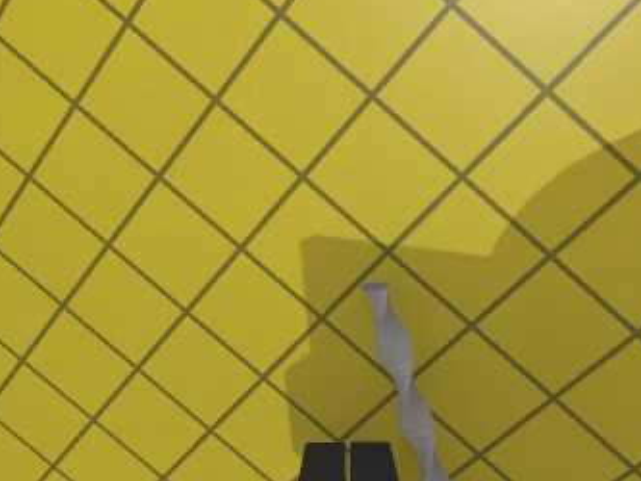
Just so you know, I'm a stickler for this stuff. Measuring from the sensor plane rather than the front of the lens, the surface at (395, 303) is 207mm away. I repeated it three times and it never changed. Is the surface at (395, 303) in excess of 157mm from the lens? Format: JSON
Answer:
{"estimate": true}
